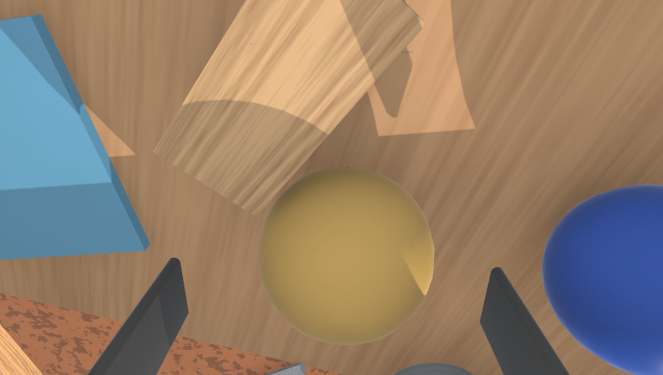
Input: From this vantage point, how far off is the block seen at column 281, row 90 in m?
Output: 0.085 metres
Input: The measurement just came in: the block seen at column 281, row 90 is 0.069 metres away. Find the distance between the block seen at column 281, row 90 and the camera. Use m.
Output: 0.069 metres
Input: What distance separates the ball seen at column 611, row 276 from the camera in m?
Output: 0.08 metres
